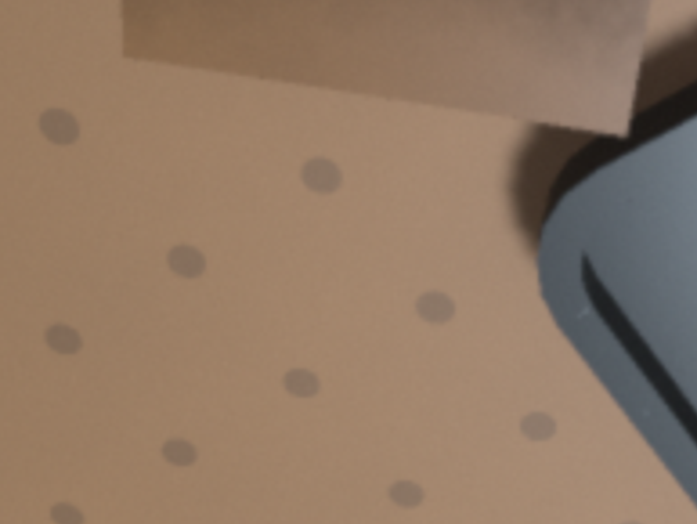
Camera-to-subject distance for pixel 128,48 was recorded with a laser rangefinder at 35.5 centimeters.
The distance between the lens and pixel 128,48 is 35.5 centimeters.
